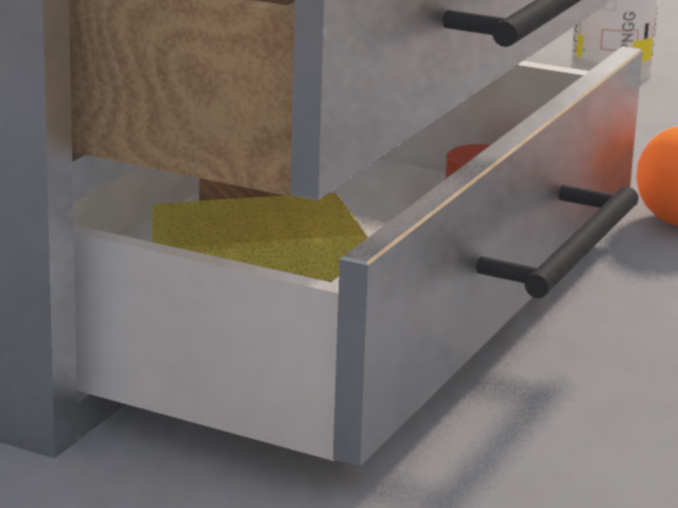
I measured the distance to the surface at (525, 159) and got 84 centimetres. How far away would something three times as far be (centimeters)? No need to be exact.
252 centimetres
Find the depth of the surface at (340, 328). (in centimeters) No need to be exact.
roughly 71 centimetres
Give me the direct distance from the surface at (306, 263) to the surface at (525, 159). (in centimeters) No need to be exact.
roughly 12 centimetres
